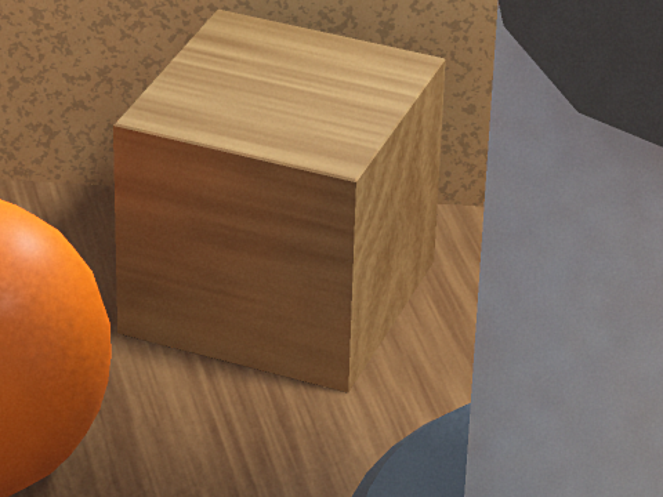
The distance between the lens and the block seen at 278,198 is 61.1 cm.
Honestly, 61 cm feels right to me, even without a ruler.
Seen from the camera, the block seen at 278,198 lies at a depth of 61.1 cm.
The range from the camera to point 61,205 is 69.6 cm.
